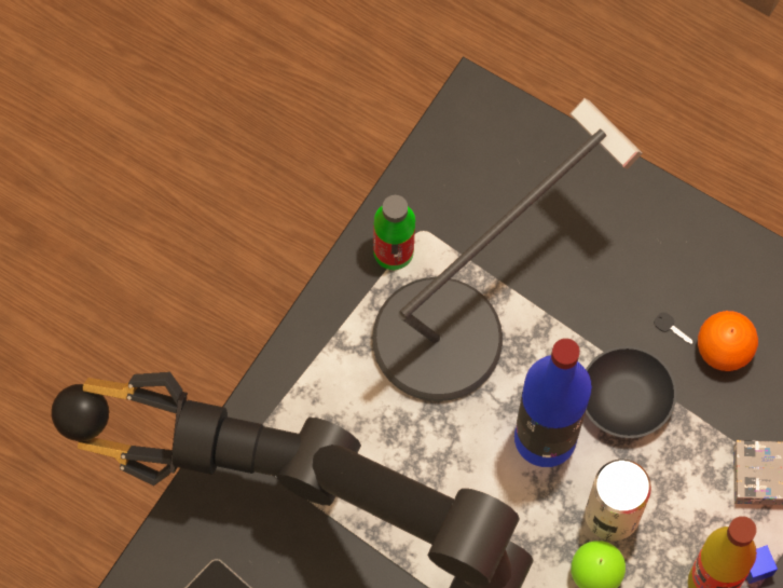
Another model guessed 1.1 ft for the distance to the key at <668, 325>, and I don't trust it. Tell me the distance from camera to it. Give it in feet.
9.4
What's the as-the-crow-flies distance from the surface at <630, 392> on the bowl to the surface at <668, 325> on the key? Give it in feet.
0.3
